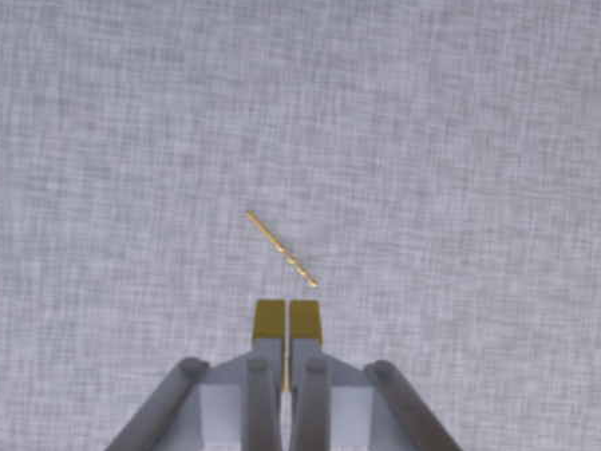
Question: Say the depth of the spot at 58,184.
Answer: 246 millimetres.

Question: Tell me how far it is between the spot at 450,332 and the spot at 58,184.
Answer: 220 millimetres.

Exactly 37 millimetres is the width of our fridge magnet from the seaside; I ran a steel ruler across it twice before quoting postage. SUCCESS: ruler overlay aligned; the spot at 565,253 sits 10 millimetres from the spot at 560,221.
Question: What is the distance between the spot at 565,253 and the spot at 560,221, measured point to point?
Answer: 10 millimetres.

